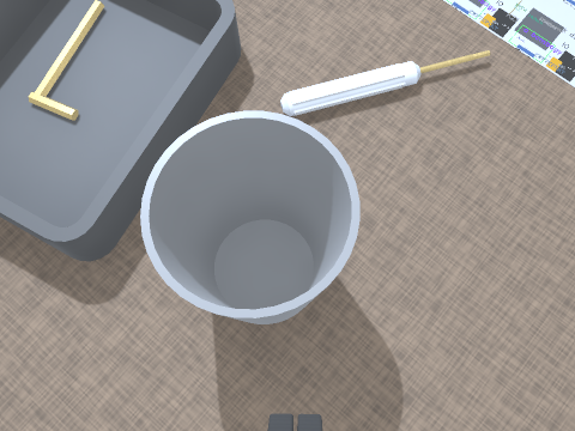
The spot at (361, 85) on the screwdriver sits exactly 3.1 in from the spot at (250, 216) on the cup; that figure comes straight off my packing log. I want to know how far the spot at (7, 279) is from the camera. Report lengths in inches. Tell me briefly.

10.6 in from the camera.

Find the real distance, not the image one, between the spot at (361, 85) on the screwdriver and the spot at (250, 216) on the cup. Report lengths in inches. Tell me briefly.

3.1 in

